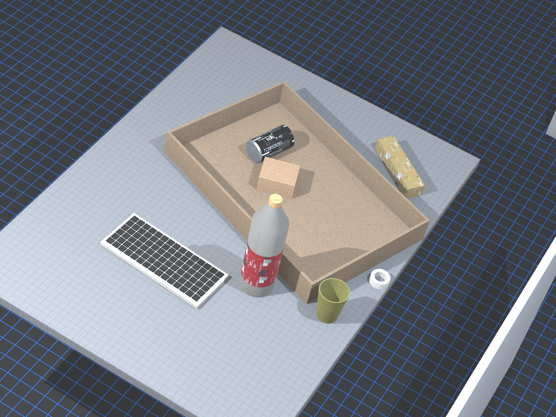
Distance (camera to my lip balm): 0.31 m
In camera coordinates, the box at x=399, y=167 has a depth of 3.44 m.
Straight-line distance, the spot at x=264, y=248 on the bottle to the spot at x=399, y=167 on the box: 0.62 m.
